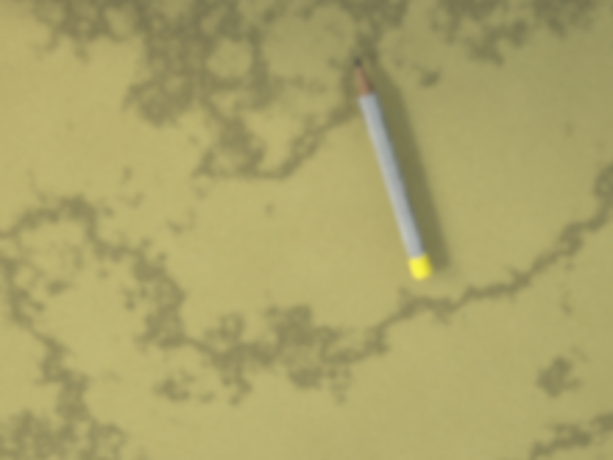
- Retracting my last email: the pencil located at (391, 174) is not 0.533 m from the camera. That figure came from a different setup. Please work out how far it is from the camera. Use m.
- 0.251 m from the camera.
